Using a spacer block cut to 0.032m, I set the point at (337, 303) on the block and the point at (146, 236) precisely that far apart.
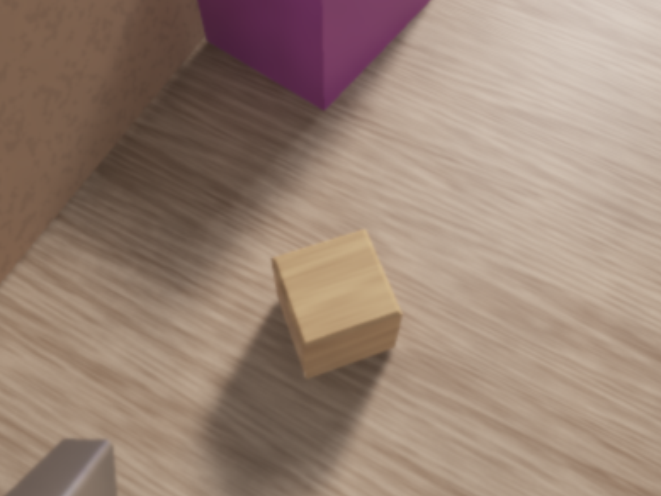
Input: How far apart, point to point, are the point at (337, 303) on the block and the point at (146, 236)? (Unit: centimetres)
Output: 3.2cm
